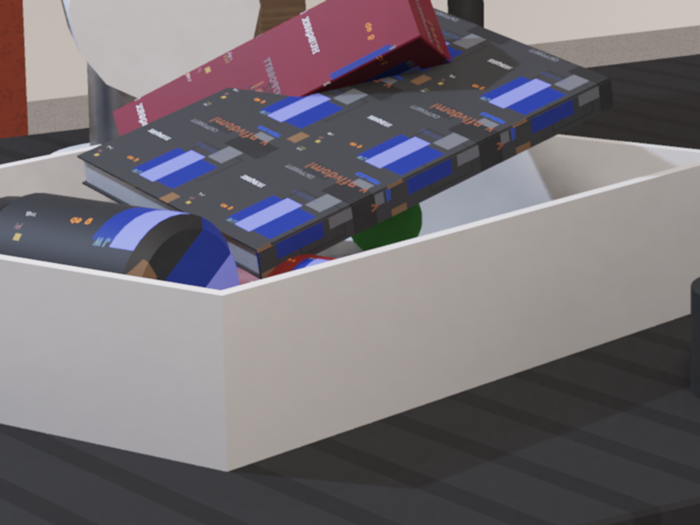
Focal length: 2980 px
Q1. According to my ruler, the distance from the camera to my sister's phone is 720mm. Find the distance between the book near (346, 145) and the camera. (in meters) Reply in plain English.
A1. The depth is 1.46 m.

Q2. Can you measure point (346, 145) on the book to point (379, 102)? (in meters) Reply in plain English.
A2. roughly 0.05 m

